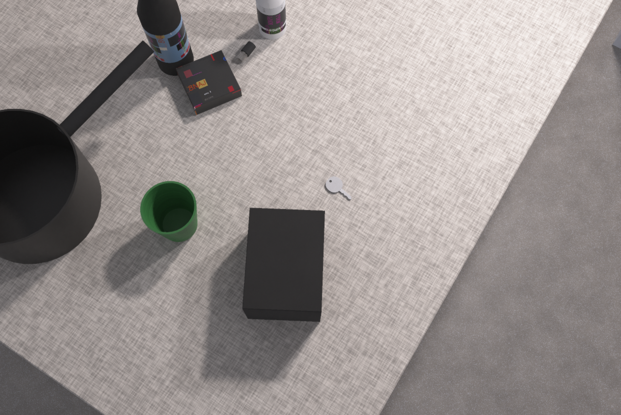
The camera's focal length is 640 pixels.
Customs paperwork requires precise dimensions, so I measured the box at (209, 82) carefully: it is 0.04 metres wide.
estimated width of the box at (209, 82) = 0.04 metres
